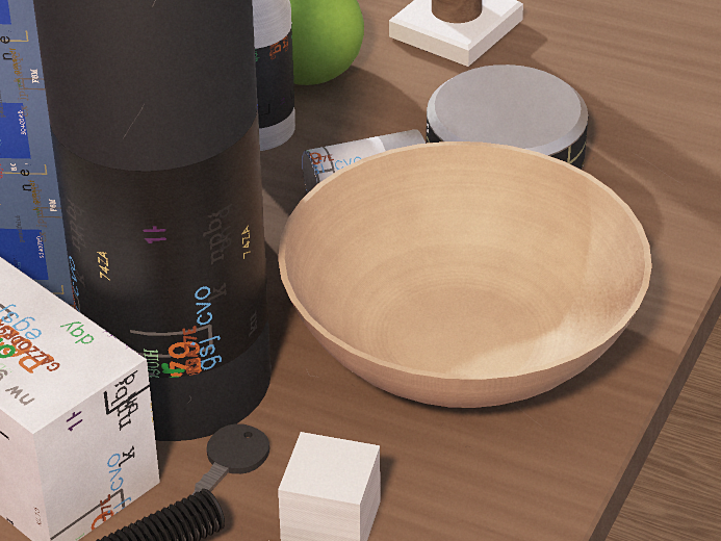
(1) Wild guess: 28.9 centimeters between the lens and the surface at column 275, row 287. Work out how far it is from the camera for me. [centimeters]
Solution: 97.5 centimeters
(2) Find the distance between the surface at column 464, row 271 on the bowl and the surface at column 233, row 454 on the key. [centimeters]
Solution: 16.5 centimeters
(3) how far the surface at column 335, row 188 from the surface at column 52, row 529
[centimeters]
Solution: 22.8 centimeters
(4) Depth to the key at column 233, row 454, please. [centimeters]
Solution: 88.1 centimeters
